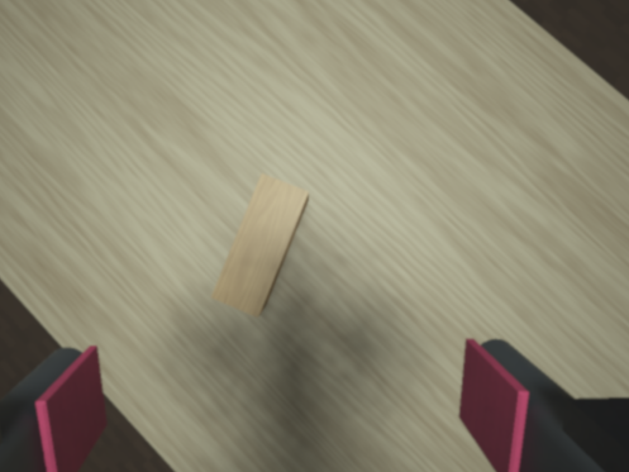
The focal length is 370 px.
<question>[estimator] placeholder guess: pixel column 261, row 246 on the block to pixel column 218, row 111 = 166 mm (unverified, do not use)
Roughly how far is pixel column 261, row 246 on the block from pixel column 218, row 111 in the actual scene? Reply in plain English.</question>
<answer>160 mm or so.</answer>
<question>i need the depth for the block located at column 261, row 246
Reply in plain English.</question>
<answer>Maybe 301 mm.</answer>
